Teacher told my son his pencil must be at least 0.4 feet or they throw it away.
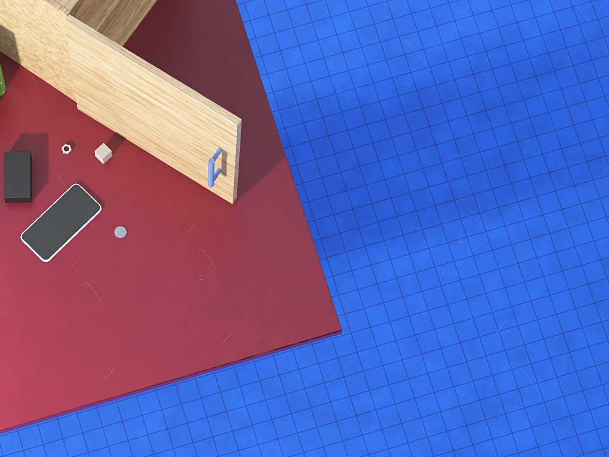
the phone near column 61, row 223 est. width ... 0.2 feet.
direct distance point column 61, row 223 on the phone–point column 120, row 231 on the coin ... 0.4 feet.
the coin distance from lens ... 14.2 feet.
